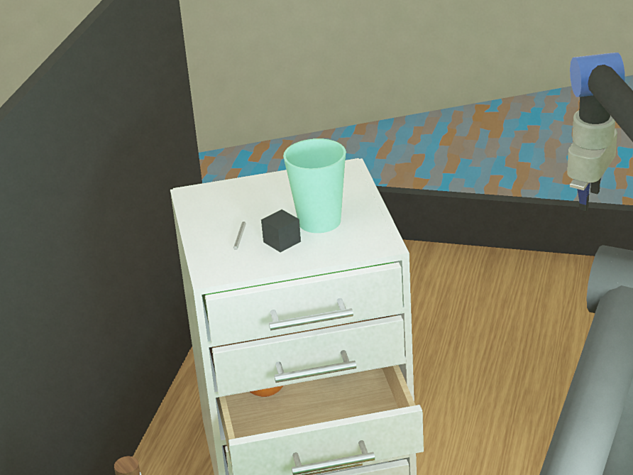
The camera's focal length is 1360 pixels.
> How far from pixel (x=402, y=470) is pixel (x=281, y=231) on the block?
0.42 m
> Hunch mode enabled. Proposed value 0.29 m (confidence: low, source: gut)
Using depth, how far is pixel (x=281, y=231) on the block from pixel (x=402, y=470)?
0.42 m
